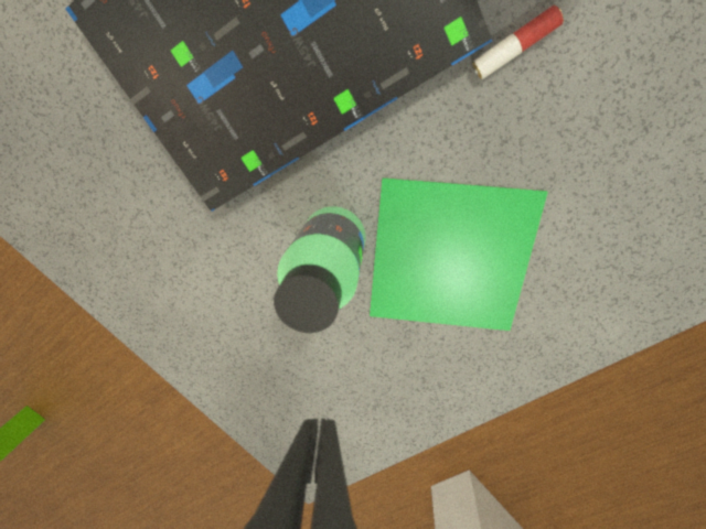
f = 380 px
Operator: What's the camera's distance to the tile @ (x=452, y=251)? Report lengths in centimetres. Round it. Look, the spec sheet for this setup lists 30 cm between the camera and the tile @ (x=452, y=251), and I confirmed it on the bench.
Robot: 30 cm
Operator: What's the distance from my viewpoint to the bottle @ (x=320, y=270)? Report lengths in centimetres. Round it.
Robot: 21 cm
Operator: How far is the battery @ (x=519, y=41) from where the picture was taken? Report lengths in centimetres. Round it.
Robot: 23 cm
